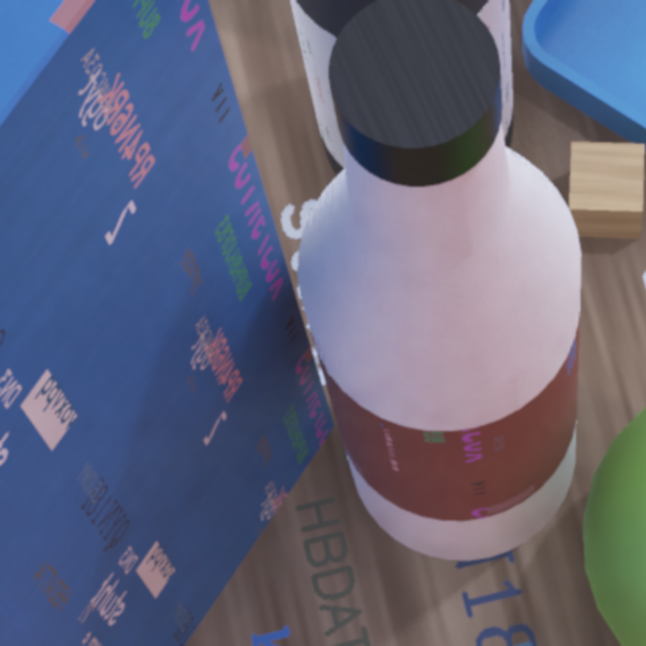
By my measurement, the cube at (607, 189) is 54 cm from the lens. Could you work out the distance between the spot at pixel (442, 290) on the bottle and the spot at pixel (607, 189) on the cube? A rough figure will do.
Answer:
The straight-line distance between the spot at pixel (442, 290) on the bottle and the spot at pixel (607, 189) on the cube is 15 cm.
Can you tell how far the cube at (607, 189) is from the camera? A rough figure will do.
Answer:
The distance from the camera to the cube at (607, 189) is 54 cm.
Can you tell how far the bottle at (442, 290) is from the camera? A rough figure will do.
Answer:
In camera coordinates, the bottle at (442, 290) has a depth of 39 cm.
